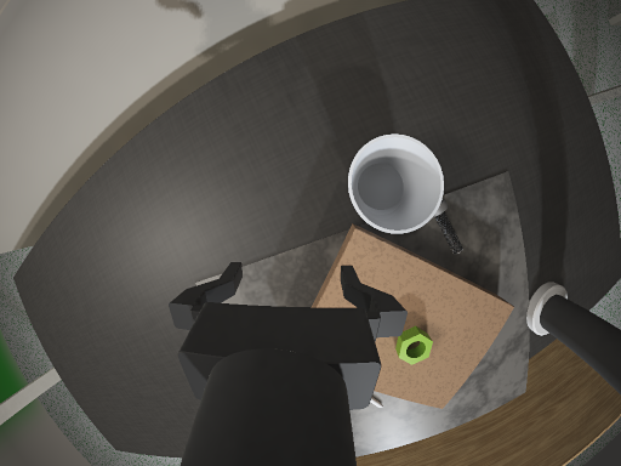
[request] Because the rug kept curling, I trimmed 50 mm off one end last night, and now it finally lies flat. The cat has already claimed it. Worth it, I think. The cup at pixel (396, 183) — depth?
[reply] Depth: 312 mm.
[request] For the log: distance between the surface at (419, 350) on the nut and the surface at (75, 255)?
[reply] About 613 mm apart.
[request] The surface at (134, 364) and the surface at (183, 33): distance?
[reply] That's roughly 589 mm.
